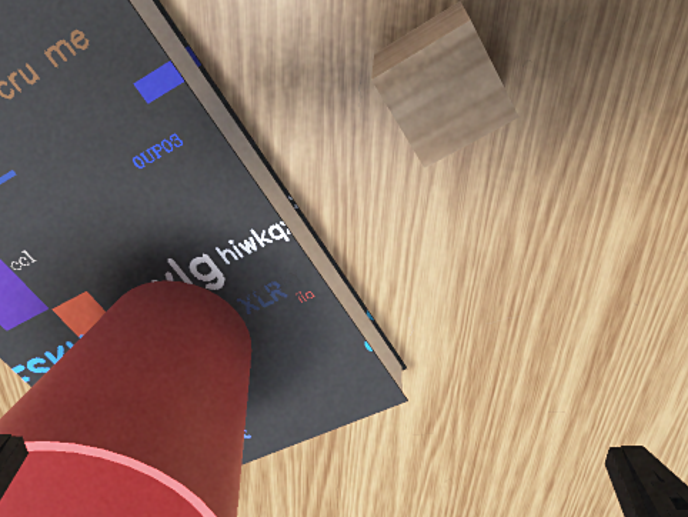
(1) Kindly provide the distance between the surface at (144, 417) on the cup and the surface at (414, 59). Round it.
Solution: about 5 in
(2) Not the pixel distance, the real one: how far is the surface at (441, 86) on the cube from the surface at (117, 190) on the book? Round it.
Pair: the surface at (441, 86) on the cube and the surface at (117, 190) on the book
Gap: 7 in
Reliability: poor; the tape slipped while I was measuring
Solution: about 4 in
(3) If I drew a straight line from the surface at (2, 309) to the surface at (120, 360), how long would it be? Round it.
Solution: about 3 in
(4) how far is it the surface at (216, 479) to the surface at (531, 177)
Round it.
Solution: about 6 in
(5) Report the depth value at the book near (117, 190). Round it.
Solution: about 8 in
